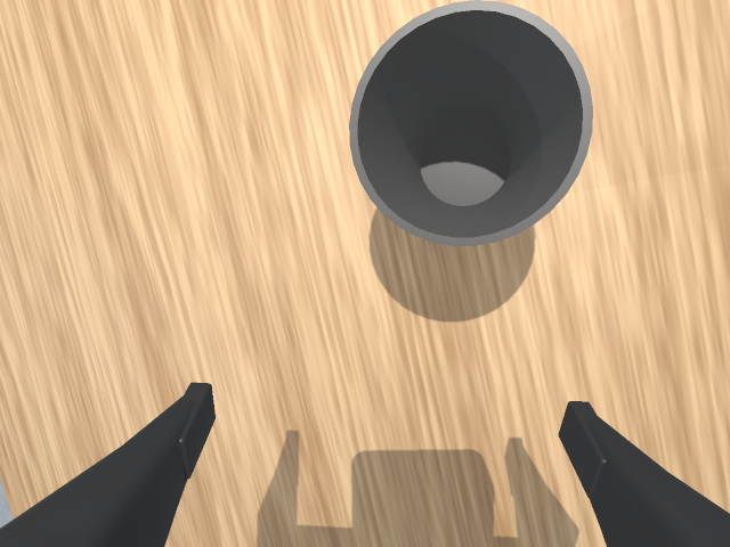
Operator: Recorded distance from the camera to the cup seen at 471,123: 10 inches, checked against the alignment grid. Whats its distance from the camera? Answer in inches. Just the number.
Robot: 10
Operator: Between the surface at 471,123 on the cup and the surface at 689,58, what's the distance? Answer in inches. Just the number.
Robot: 4.3
